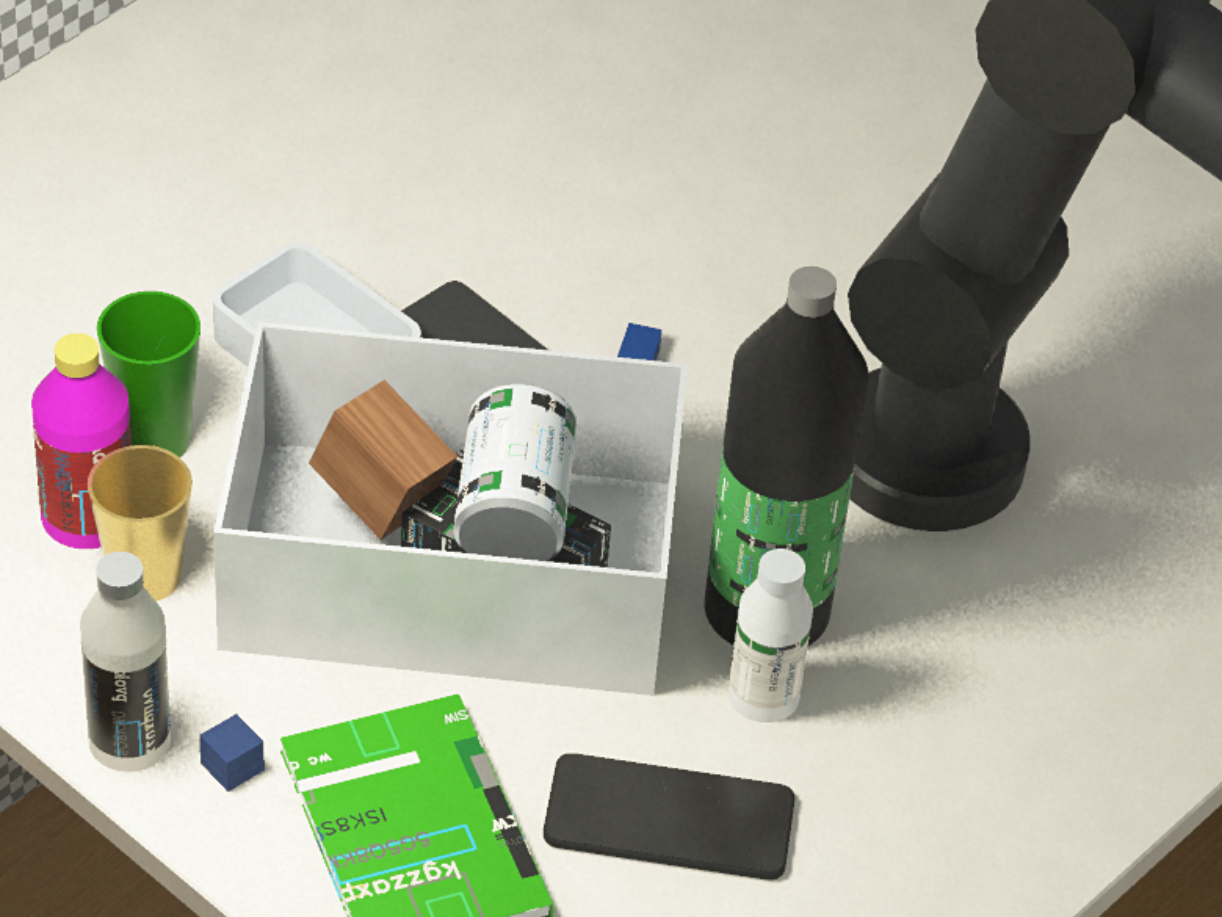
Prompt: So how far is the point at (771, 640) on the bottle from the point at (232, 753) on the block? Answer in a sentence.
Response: It's about 0.36 metres.

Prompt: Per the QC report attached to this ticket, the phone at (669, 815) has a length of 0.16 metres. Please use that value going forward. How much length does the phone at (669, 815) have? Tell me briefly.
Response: 0.16 metres end to end.

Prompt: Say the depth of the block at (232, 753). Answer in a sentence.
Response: The depth is 2.46 metres.

